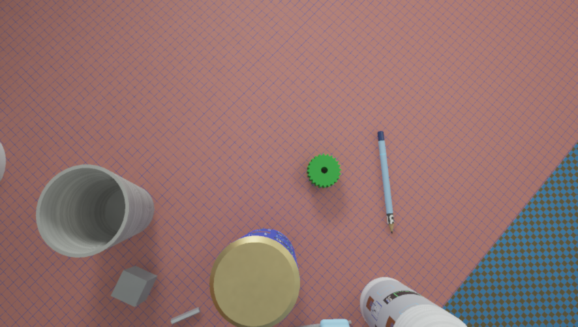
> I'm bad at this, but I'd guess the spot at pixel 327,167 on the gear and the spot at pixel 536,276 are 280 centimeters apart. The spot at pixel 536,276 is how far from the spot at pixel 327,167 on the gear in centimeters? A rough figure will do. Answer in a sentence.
Taking depth into account, the spot at pixel 327,167 on the gear and the spot at pixel 536,276 are 133 centimeters apart.
